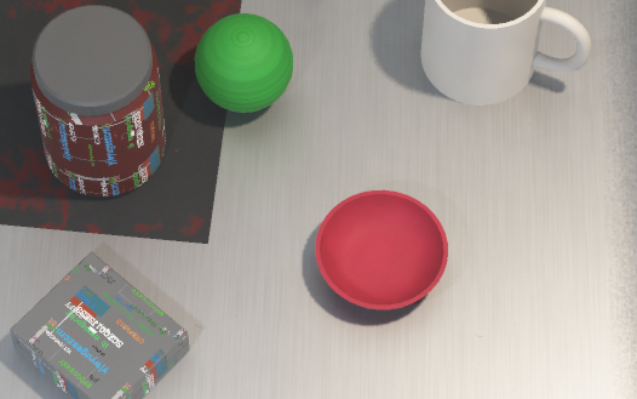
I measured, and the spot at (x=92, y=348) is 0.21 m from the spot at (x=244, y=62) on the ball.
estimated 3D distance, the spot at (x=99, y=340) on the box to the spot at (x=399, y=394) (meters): 0.19
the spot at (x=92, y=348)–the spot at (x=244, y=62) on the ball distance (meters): 0.21
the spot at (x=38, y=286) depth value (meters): 1.47
